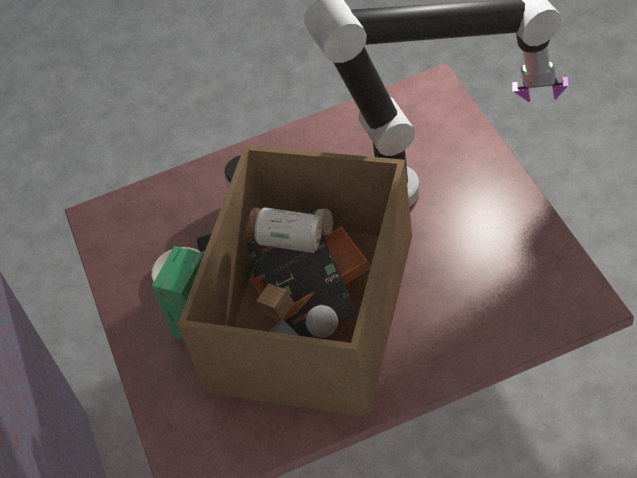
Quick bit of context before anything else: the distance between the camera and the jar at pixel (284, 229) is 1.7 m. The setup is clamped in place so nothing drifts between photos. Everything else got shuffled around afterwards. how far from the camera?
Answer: 1.7 m
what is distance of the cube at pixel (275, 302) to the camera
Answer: 1.67 m
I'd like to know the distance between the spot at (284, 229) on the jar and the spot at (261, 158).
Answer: 0.17 m
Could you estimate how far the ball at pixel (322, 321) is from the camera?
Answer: 1.69 m
